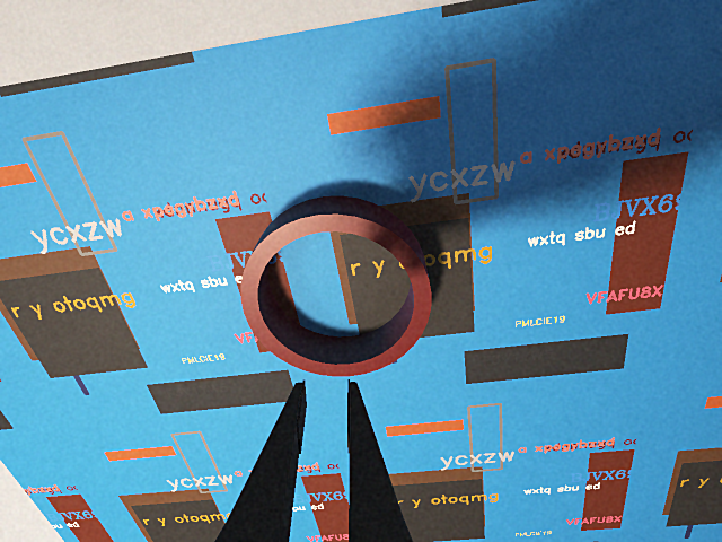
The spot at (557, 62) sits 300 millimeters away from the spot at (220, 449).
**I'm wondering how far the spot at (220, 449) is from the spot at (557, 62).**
300 millimeters

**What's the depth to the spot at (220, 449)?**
~310 millimeters

